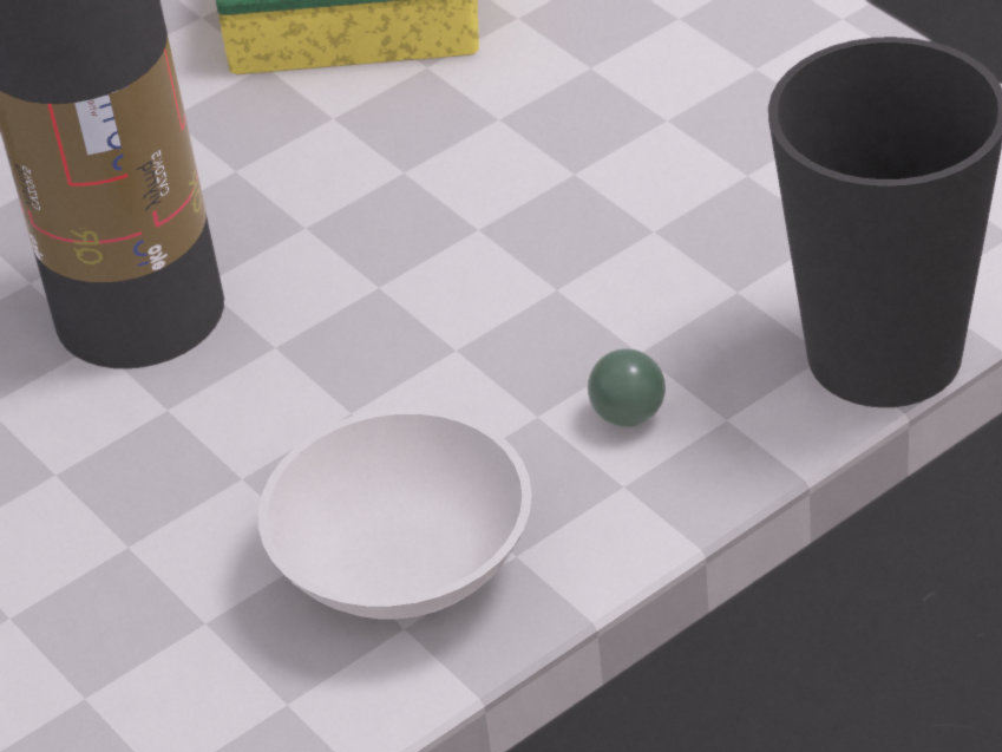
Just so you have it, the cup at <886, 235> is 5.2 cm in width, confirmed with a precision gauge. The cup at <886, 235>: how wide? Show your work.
Actual size ~ 5.2 cm, as given
So the width is 5.2 cm.
